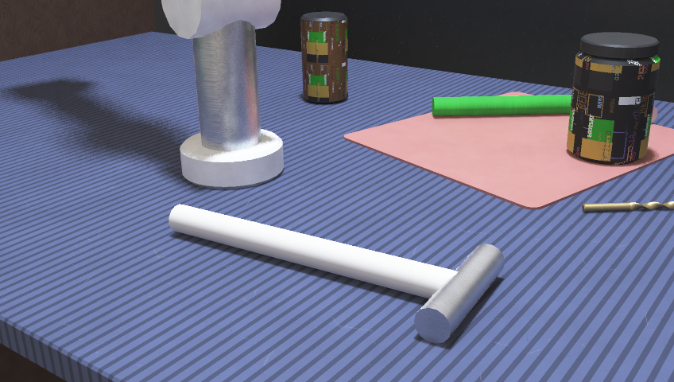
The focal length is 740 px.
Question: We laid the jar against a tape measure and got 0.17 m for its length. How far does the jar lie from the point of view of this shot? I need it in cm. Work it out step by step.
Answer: Physical size ≈ 17.0 cm, as given
Edge pixels: (606, 164), (620, 33)
Size in pixels = sqrt((620 - 606)^2 + (164 - 33)^2) = 132 px
Distance = focal length * physical size / size in pixels = 740 * 17.0 / 132 = 95.3 cm
